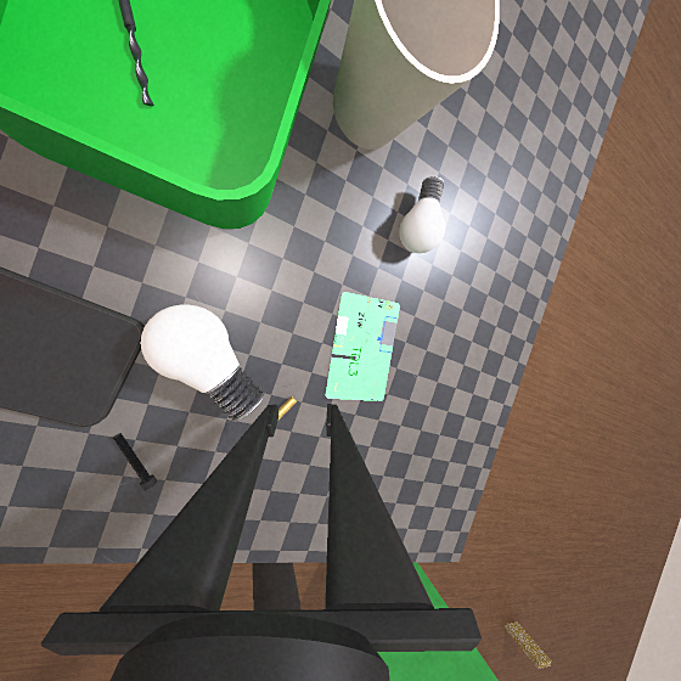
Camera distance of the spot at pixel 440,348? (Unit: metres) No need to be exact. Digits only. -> 0.24
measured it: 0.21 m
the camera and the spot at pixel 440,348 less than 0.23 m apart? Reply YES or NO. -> YES
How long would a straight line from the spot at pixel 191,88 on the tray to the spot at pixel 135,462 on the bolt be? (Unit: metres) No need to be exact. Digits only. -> 0.2
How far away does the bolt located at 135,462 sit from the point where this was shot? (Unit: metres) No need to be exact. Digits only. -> 0.14
